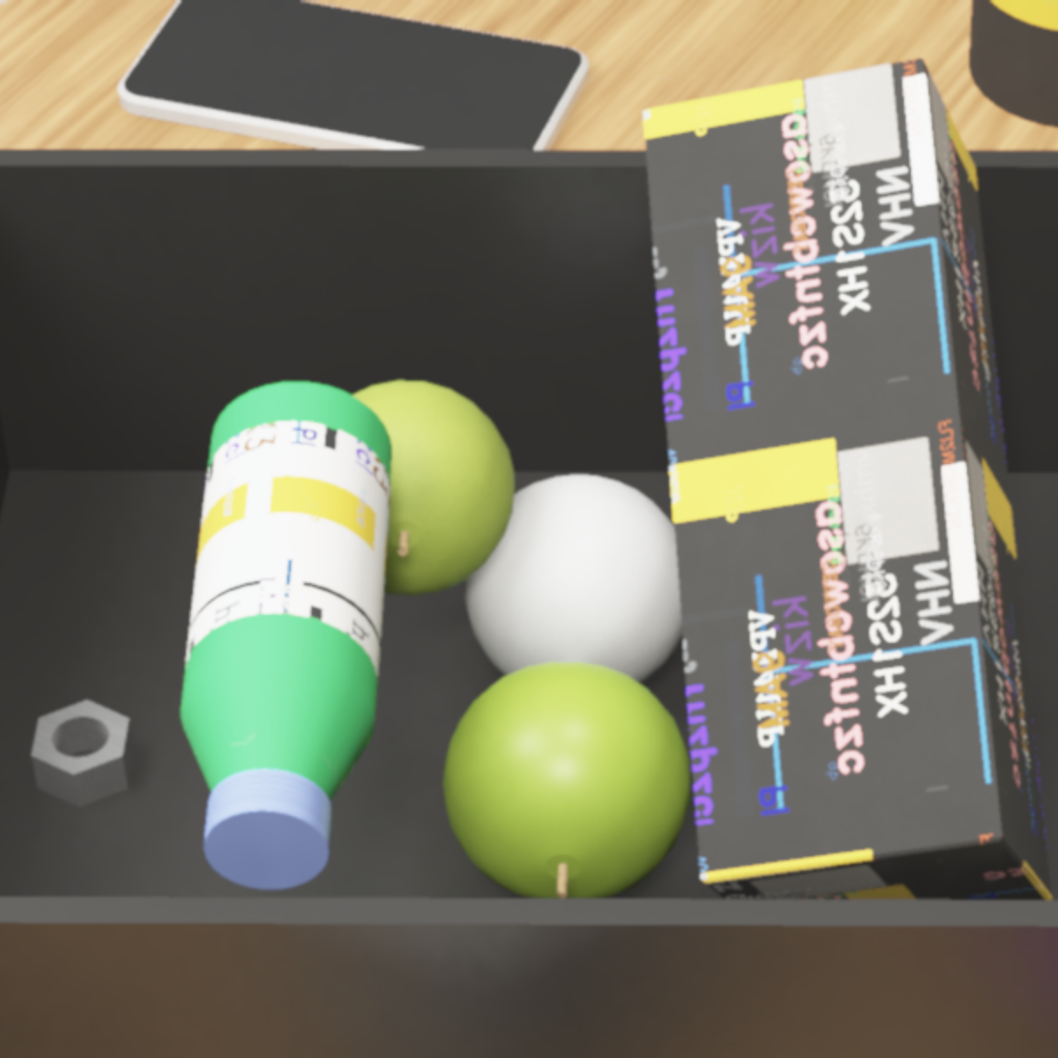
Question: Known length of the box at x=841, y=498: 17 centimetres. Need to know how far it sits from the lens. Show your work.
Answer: Actual size = 17.0 cm (your figure)
Opposite edges: (792, 82), (877, 899)
Size in the image = sqrt((877 - 792)^2 + (899 - 82)^2) = 821 px
Focal length: about 3740 px
Distance = focal length * actual size / size in the image = 3740 * 17.0 / 821 = 77.4 cm
